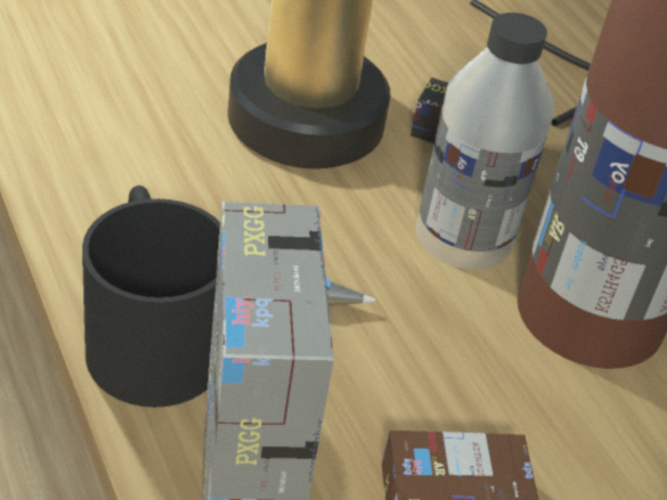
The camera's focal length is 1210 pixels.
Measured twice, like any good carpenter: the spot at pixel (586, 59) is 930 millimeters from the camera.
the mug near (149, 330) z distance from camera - 594 millimeters
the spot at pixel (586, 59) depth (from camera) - 930 millimeters
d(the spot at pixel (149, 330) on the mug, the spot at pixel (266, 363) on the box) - 167 millimeters
